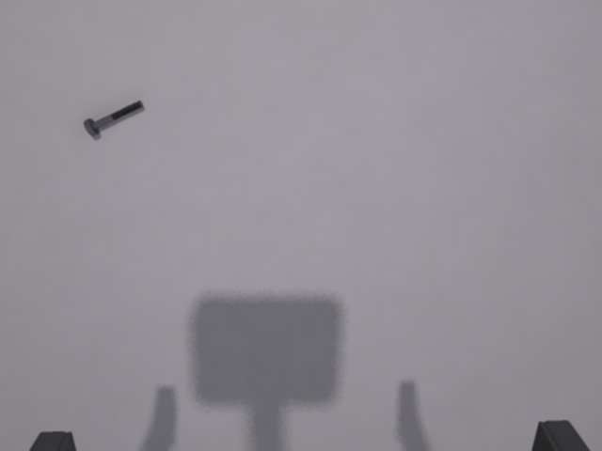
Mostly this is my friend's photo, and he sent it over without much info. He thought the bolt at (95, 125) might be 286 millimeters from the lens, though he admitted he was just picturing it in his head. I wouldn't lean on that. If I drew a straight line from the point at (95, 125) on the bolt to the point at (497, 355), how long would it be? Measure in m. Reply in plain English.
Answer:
About 0.23 m.
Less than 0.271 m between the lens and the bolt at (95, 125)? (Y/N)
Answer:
Y
